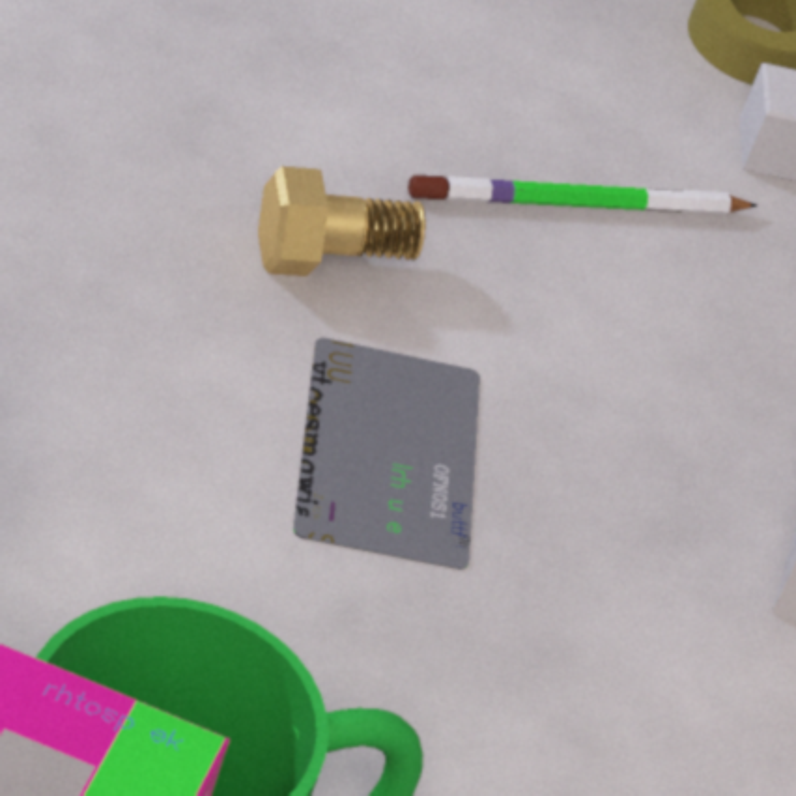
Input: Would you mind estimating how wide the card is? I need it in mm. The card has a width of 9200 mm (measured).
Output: That 9200 mm doesn't fit this picture. I'd estimate 54 mm.
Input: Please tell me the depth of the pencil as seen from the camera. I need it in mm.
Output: 1045 mm
